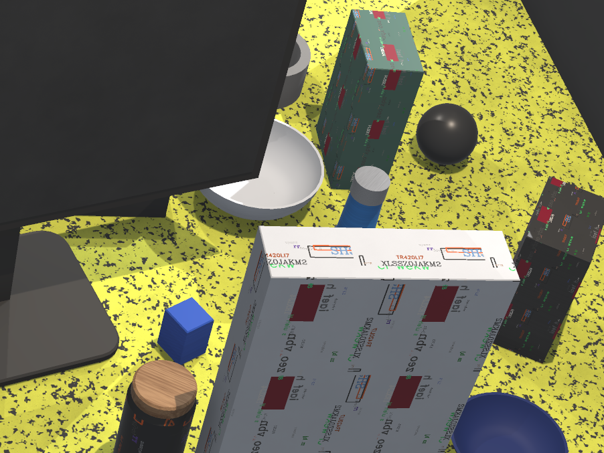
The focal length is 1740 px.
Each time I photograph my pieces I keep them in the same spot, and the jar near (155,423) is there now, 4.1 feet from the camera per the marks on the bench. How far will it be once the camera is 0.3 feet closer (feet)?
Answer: 3.8 feet.
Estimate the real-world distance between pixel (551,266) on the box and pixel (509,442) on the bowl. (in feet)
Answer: About 0.5 feet.
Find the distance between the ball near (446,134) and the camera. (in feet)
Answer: About 5.3 feet.
